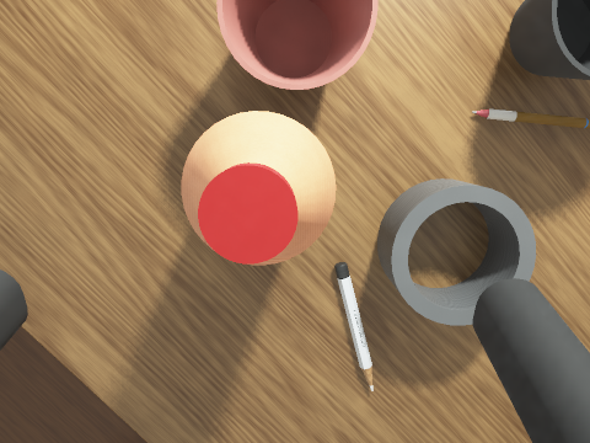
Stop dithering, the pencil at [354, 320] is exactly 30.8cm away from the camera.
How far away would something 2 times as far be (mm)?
616 millimeters

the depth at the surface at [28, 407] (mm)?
1059 millimeters

